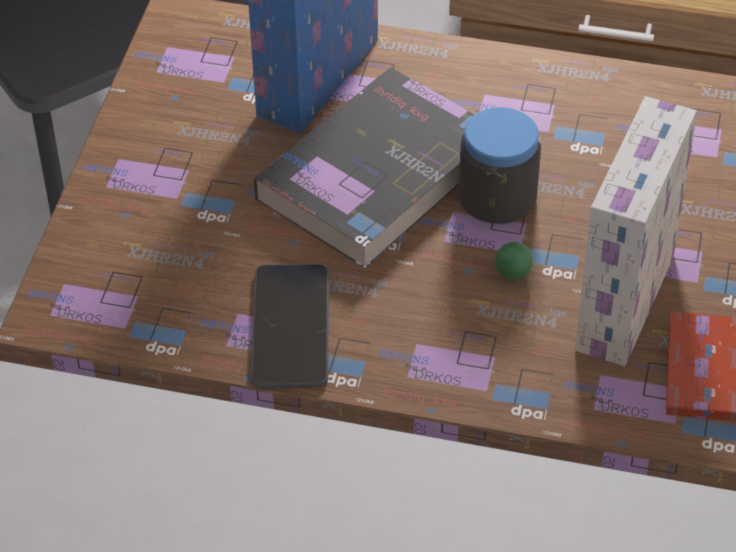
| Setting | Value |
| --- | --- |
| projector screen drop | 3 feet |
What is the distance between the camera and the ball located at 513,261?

around 7 feet

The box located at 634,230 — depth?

around 6 feet

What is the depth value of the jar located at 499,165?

around 7 feet

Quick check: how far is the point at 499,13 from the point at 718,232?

around 4 feet

